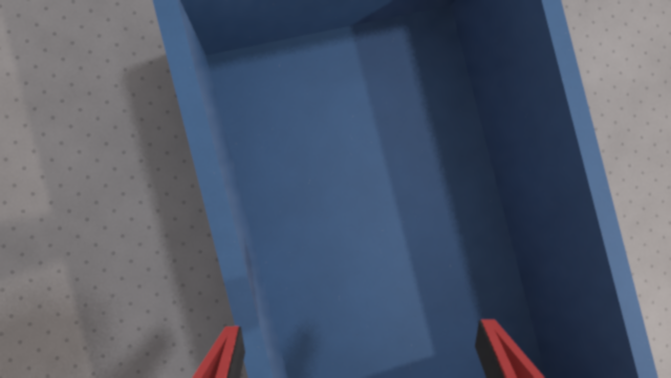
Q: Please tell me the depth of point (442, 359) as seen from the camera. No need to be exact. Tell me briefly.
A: The depth of point (442, 359) is 23 cm.
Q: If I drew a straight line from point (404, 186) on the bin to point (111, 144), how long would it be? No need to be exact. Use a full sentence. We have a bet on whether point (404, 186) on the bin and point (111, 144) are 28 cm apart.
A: Between point (404, 186) on the bin and point (111, 144), the distance is 15 cm.
